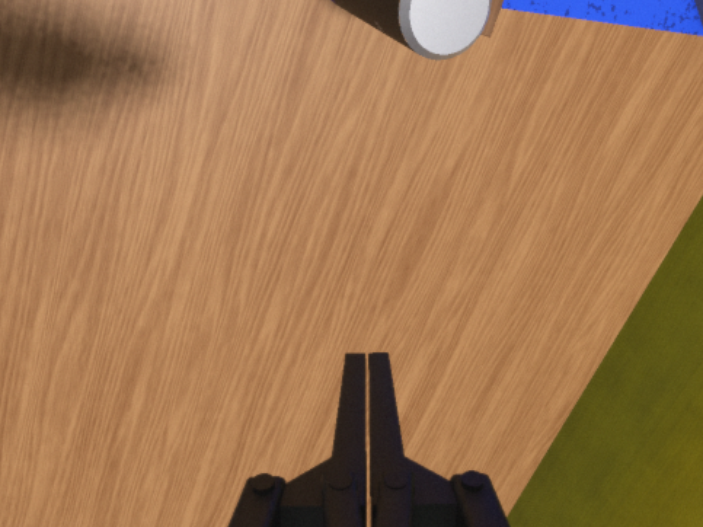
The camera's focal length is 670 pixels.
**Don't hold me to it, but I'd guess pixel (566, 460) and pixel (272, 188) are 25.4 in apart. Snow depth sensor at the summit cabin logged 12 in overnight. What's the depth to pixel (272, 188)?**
Roughly 19.9 in

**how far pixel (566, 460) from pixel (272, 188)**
Roughly 27.8 in

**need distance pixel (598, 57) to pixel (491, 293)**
Roughly 9.1 in

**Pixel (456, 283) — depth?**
Roughly 24.6 in

